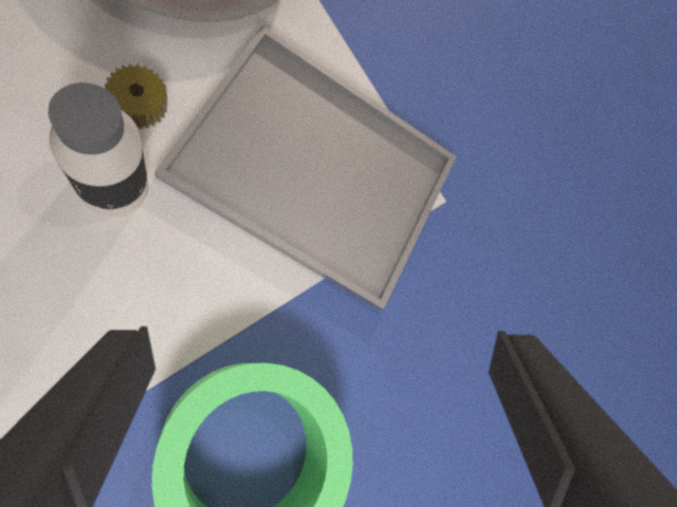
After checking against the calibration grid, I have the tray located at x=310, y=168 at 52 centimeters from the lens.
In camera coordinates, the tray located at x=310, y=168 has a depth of 52 centimeters.
